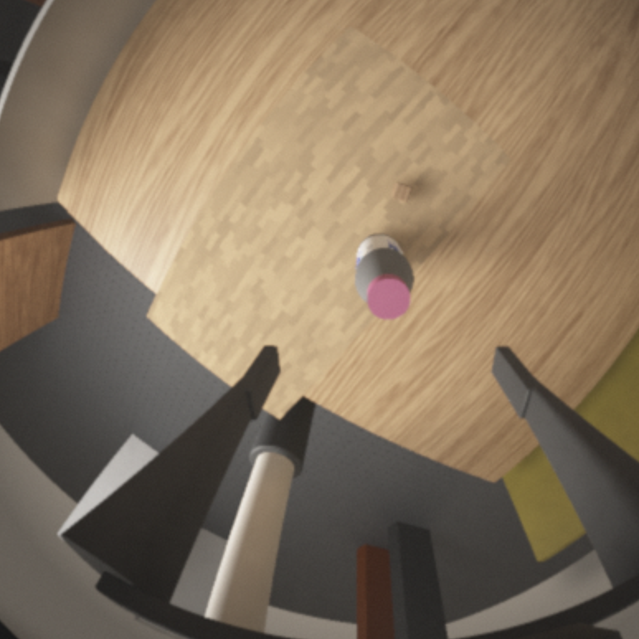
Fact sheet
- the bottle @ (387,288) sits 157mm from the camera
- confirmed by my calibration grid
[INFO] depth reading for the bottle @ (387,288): 157mm
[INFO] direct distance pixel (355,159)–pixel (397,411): 262mm
